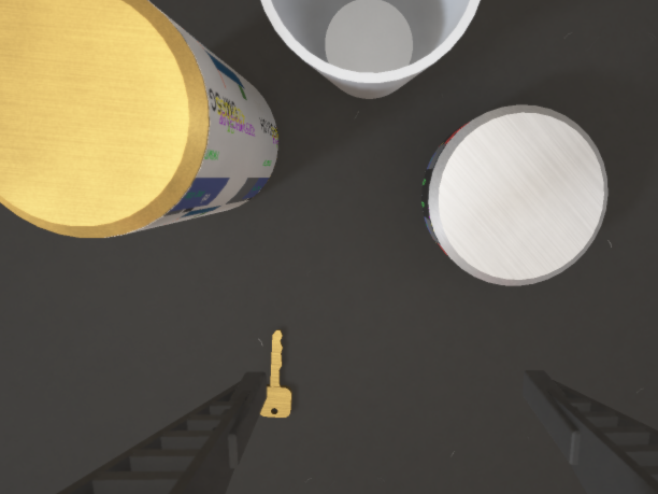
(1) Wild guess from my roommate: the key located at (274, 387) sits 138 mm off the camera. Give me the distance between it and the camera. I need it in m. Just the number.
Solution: 0.254
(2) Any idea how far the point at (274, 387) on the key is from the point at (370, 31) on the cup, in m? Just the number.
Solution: 0.198
